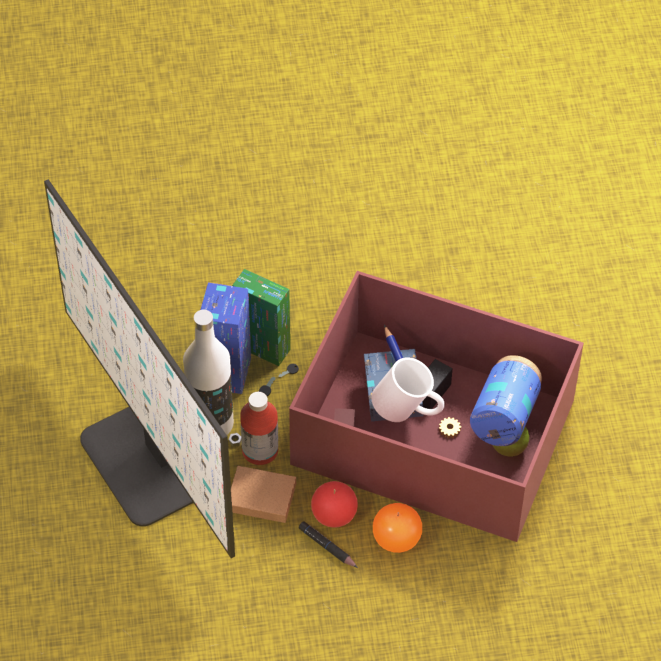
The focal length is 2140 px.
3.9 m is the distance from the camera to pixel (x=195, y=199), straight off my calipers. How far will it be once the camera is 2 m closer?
1.9 m
